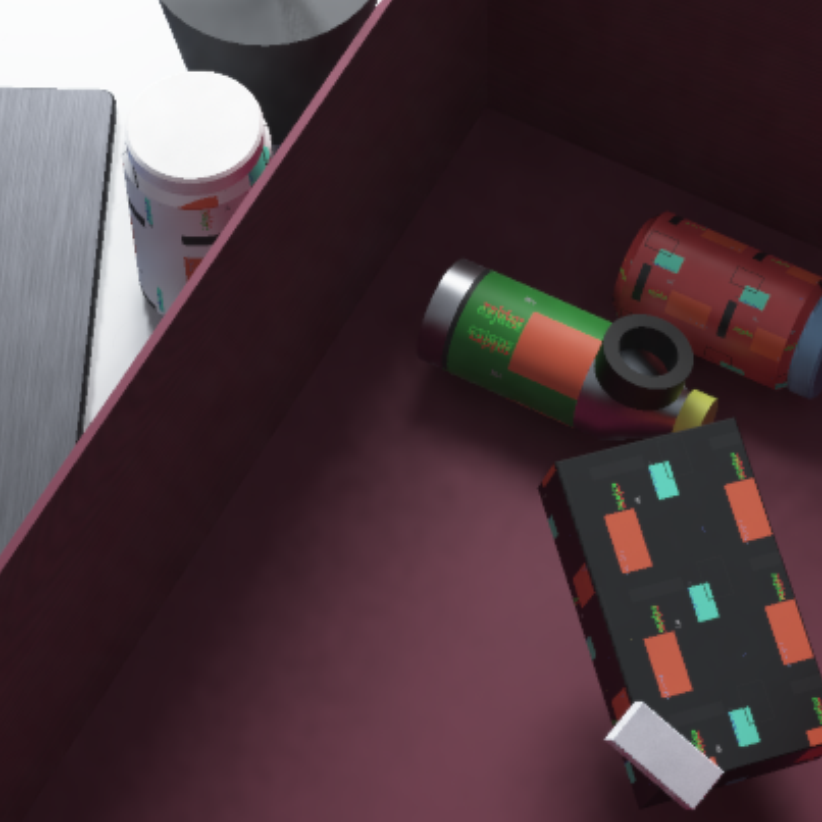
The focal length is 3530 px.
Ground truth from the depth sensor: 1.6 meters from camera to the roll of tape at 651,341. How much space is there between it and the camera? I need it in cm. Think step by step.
Depth ≈ 160.0 cm (as stated)
No estimate is needed, so the answer is 160.0 cm.
